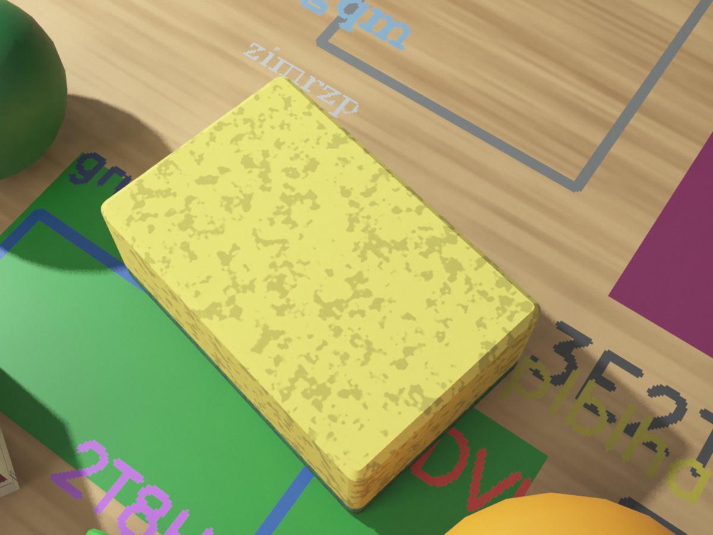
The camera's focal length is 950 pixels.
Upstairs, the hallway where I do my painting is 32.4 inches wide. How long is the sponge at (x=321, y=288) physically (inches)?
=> 4.2
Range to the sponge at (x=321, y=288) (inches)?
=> 9.5
